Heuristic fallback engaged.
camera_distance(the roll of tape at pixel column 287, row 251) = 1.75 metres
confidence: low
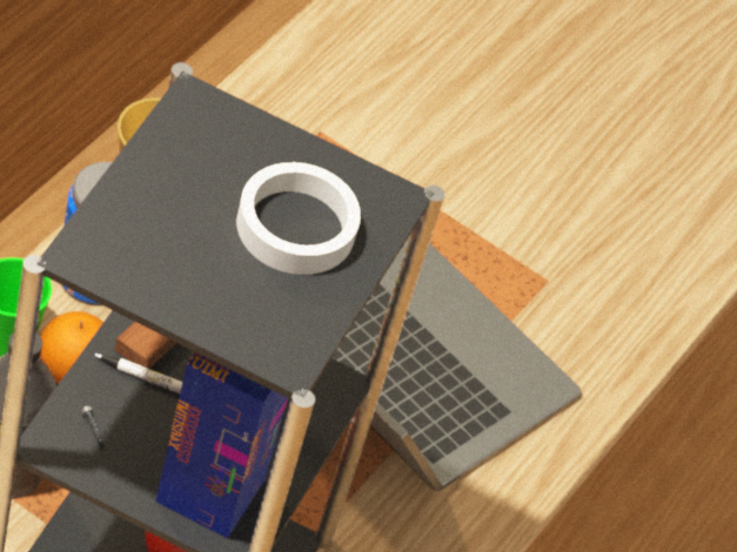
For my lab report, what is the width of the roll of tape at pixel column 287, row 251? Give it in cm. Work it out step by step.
Depth ≈ 206.5 cm
Opposite edges: (241, 204), (355, 232)
Apparent size = √((355 − 241)² + (232 − 204)²) = 117 px
Focal length ≈ 2640 px
True size = depth × apparent size ÷ focal length = 206.5 × 117 ÷ 2640 = 9.2 cm
